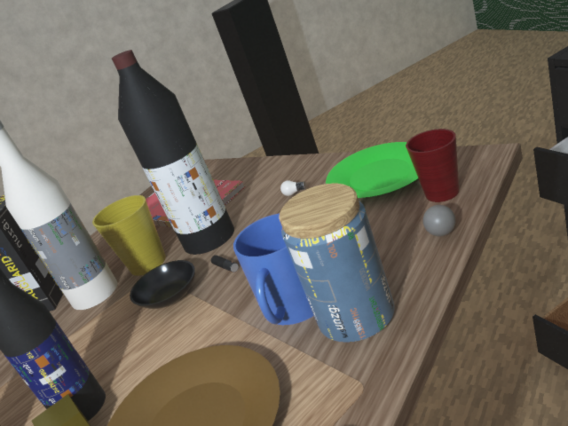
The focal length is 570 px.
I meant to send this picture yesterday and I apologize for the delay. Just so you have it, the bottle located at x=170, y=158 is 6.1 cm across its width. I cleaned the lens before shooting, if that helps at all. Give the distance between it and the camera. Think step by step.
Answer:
True size = 6.1 cm (given)
Edge pixels: (141, 164), (193, 138)
Size in the image = √((193 − 141)² + (164 − 138)²) = 58 px
Distance = focal length × true size / size in the image = 570 × 6.1 / 58 = 59.9 cm
